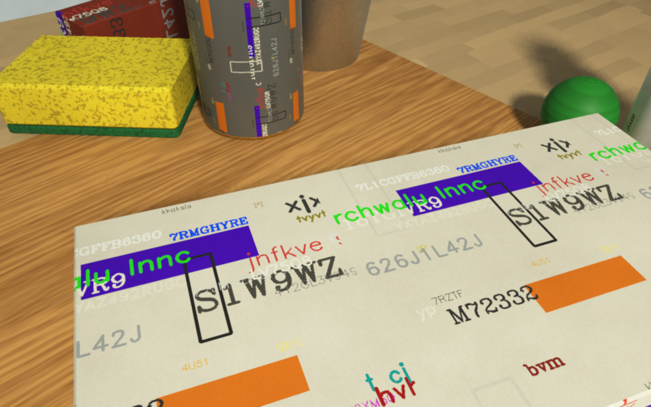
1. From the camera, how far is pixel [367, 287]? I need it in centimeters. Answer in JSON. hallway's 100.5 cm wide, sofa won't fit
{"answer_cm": 15.8}
